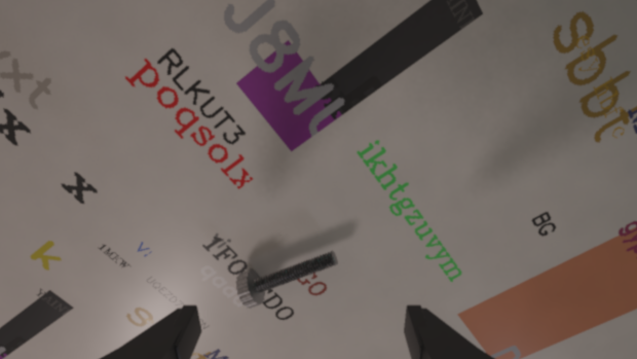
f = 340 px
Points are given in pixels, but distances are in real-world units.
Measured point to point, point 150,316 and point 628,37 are 27.7 cm apart.
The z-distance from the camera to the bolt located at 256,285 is 17.8 cm.
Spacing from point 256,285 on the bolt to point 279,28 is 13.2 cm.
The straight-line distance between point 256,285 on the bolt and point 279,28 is 13.2 cm.
